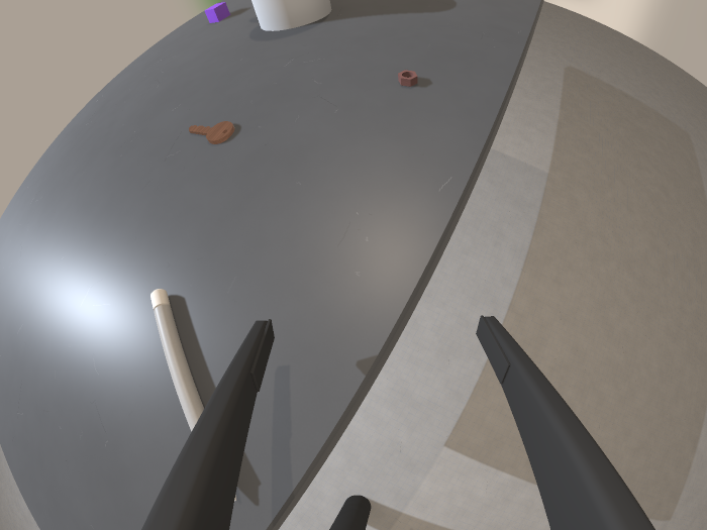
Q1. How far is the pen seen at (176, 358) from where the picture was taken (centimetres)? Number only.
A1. 12.7

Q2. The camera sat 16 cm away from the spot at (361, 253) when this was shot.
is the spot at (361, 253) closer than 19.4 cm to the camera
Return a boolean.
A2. true

